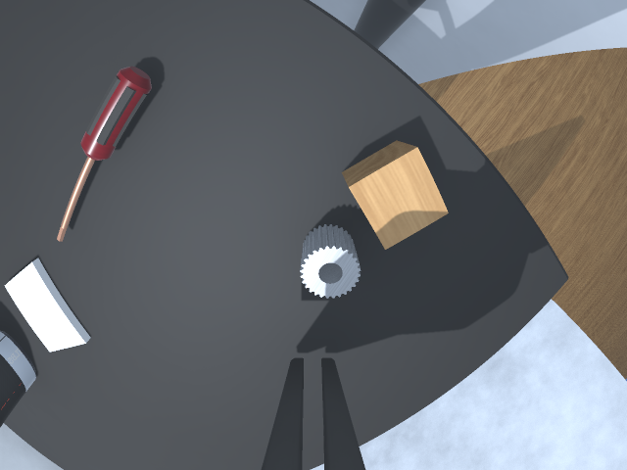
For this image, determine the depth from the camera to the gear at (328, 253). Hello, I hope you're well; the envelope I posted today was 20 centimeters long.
Around 10.1 centimeters
